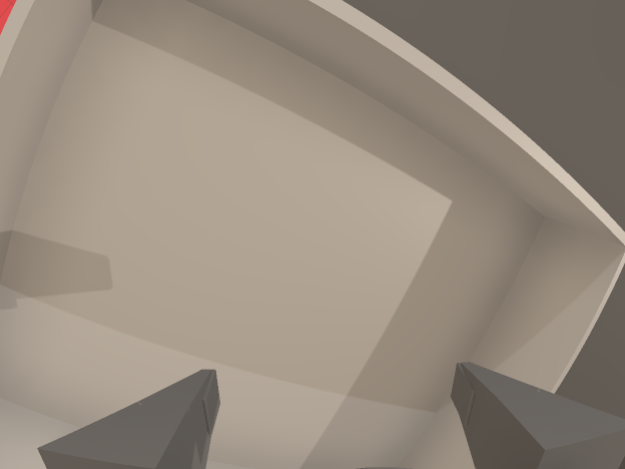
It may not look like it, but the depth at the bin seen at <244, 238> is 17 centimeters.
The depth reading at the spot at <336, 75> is 16.1 centimeters.
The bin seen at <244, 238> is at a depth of 17 centimeters.
